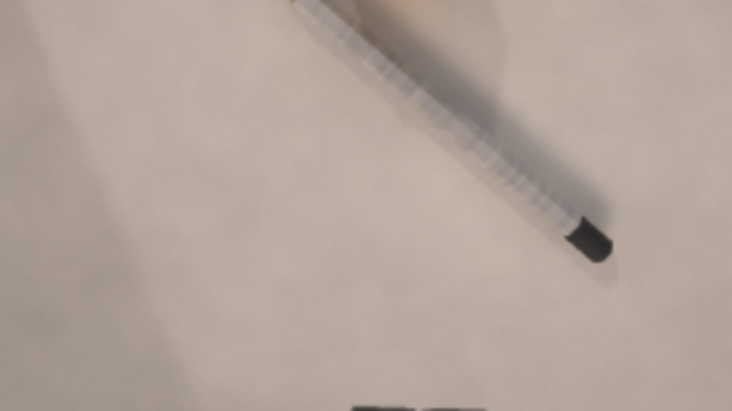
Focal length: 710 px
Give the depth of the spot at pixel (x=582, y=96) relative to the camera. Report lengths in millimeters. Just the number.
185

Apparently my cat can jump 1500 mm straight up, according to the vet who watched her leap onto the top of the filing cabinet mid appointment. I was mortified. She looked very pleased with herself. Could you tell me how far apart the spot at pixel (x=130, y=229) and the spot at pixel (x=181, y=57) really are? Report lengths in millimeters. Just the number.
52

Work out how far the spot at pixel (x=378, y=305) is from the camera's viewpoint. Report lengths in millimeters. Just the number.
209

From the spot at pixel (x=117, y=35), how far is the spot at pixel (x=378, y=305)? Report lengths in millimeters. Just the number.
103

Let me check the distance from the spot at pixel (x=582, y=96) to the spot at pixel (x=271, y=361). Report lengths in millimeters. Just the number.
118

